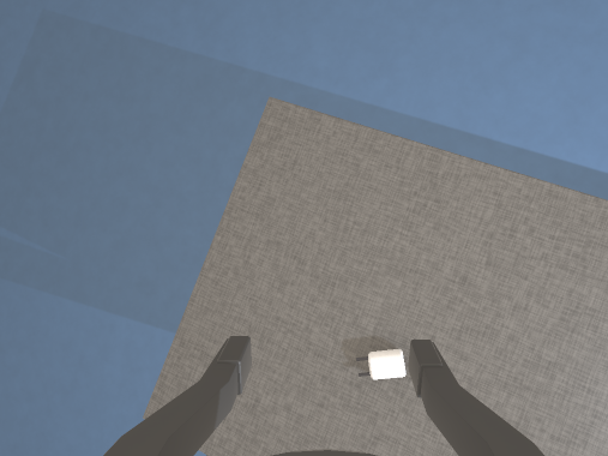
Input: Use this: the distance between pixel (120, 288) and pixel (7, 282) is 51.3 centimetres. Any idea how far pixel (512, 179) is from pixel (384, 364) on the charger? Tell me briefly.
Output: It comes to 26.4 centimetres.
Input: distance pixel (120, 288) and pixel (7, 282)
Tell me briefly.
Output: 51.3 centimetres
